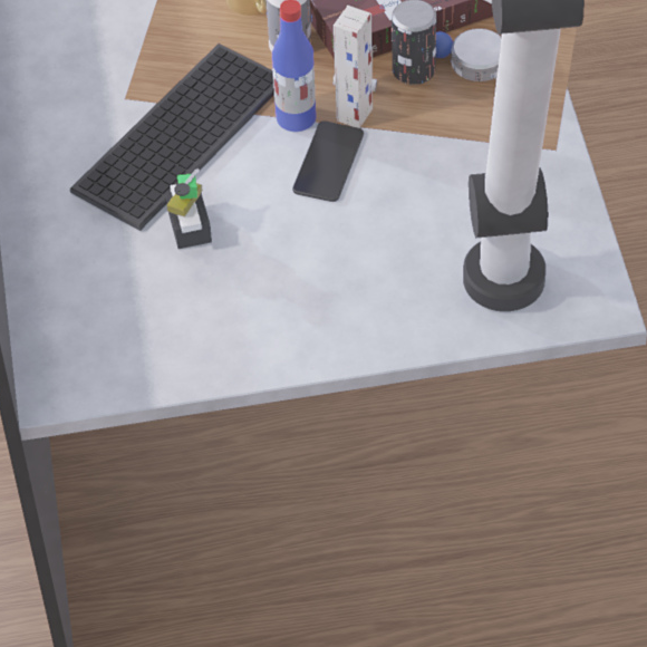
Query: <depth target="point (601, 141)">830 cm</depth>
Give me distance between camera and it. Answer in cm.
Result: 830 cm from the camera.
